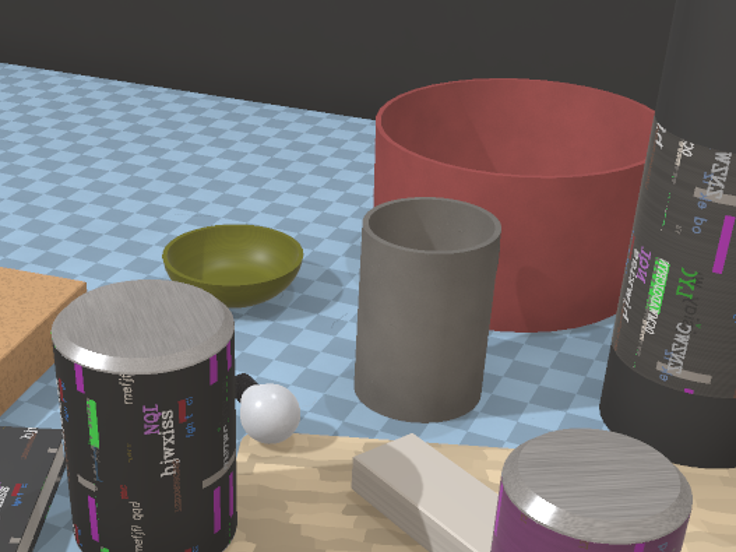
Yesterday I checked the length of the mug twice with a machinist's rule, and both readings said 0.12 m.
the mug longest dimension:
0.12 m.
